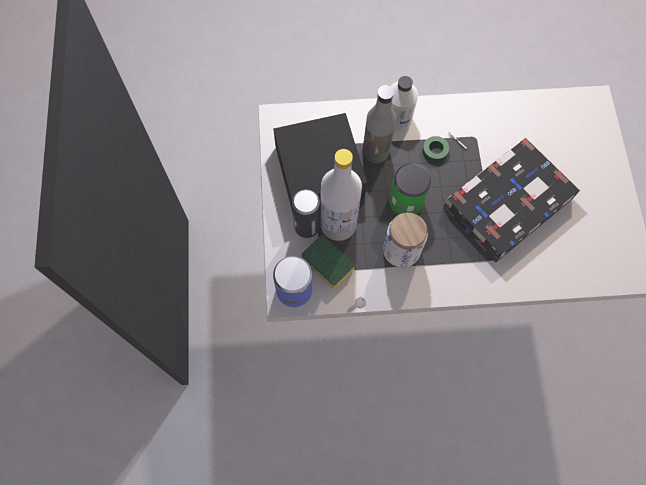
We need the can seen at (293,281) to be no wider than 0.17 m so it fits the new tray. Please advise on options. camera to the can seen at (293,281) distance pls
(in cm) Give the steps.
Physical size ≈ 7.1 cm
Opposite edges: (274, 281), (311, 281)
Size in the image = 311 − 274 = 37 px
Focal length ≈ 670 px
Distance = focal length × physical size / size in the image = 670 × 7.1 / 37 = 128.6 cm
